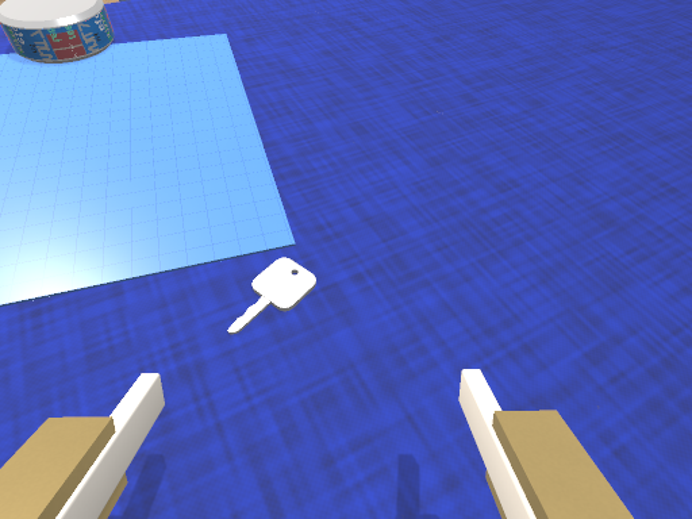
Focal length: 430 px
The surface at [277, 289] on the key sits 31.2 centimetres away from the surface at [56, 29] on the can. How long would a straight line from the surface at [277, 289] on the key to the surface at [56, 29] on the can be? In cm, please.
31.2

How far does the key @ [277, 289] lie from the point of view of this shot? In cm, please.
22.3

